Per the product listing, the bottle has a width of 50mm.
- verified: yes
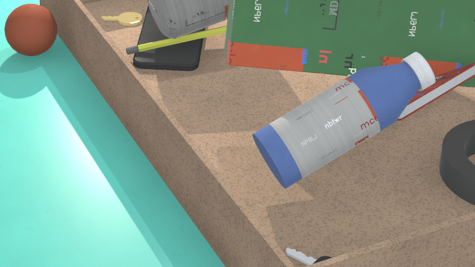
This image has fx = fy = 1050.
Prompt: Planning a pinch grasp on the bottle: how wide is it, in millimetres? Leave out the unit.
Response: 50

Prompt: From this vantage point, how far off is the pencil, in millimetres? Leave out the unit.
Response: 1123

